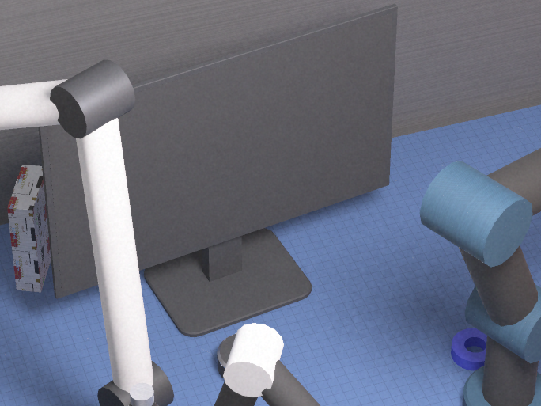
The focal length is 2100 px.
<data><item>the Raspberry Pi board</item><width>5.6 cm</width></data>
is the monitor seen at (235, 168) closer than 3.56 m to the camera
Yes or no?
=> Yes
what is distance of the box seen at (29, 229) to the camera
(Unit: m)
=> 3.1 m
